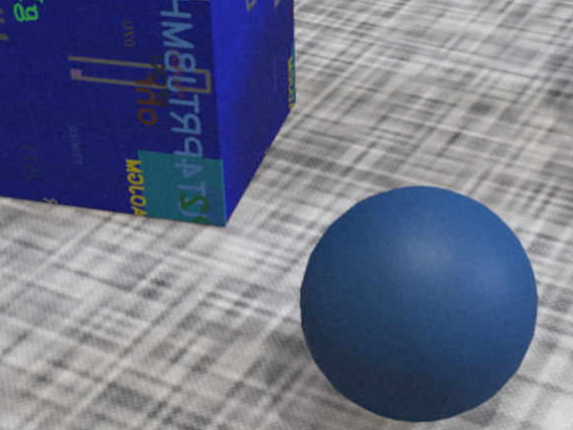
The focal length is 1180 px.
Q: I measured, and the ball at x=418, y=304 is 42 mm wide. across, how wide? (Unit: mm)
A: 42
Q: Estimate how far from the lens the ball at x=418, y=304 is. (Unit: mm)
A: 200
